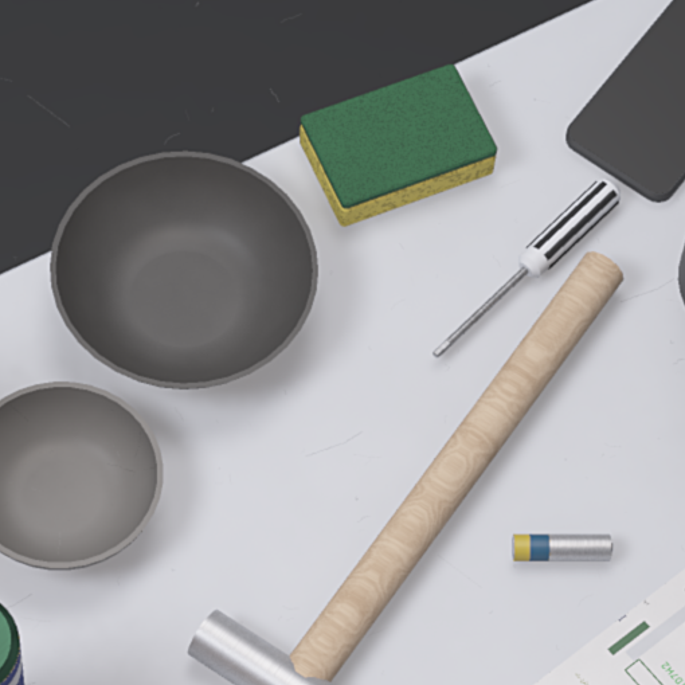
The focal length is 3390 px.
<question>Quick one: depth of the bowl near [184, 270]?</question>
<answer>It's roughly 1.79 meters from the lens.</answer>
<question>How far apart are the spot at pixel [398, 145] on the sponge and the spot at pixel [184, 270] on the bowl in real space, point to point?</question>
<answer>Estimated: 0.13 meters.</answer>
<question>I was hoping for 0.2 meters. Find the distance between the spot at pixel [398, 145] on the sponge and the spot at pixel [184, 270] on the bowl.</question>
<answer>That's roughly 0.13 meters.</answer>
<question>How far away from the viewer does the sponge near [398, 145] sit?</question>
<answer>Around 1.81 meters.</answer>
